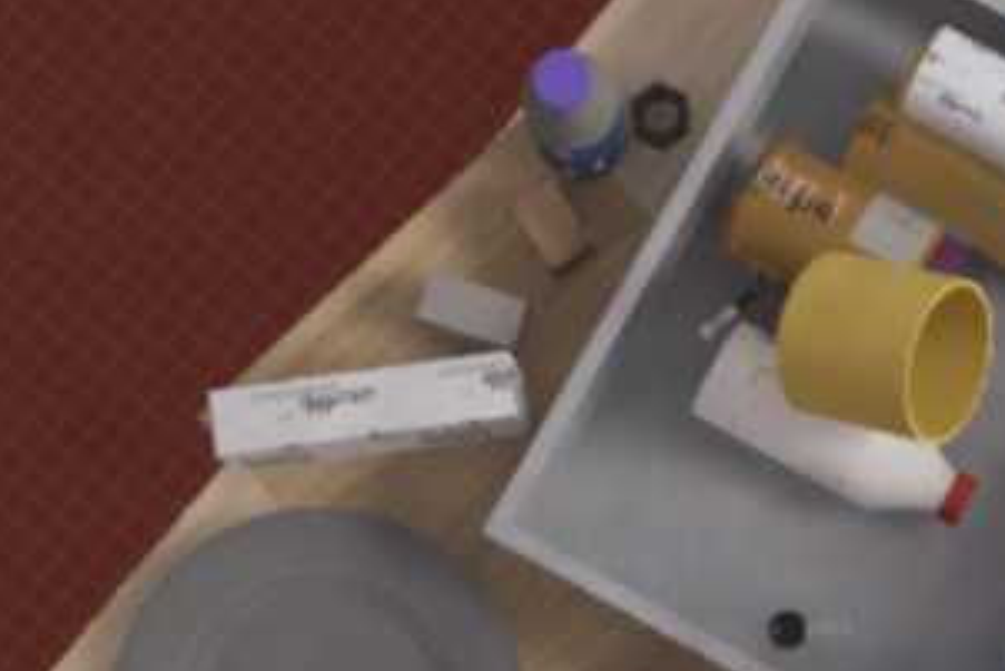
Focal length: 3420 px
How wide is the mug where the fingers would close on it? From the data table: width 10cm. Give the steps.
Physical size ≈ 10.0 cm, as given
There's nothing to calculate: the width is 10.0 cm.
